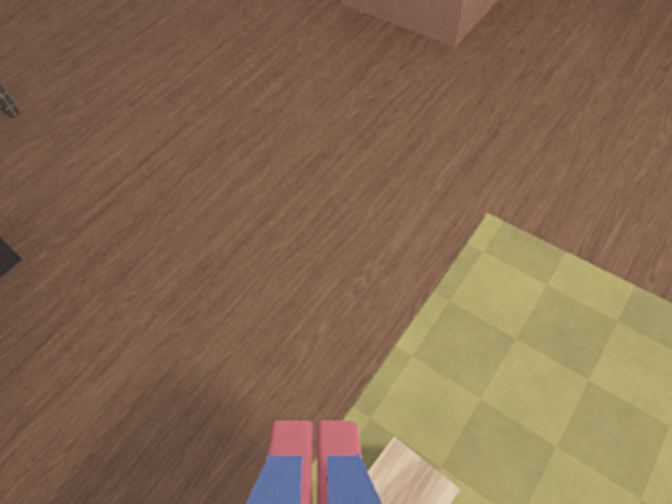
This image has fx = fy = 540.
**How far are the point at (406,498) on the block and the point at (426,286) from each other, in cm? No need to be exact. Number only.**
105

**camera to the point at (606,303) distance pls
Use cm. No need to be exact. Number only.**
44

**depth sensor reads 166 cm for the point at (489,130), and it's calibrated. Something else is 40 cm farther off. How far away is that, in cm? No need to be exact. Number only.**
206

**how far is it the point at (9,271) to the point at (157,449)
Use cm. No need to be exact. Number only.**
68

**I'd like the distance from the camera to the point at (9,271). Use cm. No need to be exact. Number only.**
144

